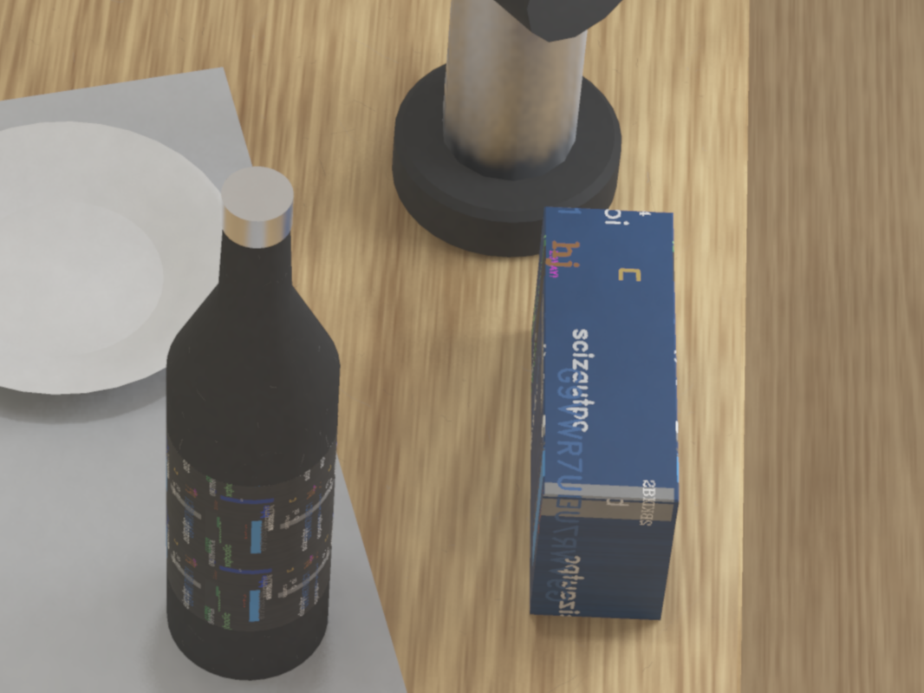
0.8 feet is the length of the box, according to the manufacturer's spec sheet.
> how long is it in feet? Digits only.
0.8
